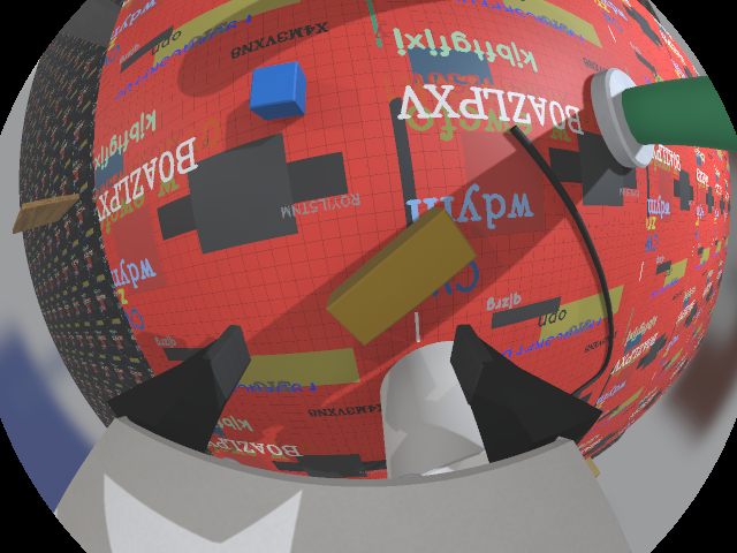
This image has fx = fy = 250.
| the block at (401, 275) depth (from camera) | 11.5 cm |
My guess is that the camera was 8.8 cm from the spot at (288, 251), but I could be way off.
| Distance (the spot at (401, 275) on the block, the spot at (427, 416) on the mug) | 7.1 cm |
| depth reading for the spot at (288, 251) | 13.3 cm |
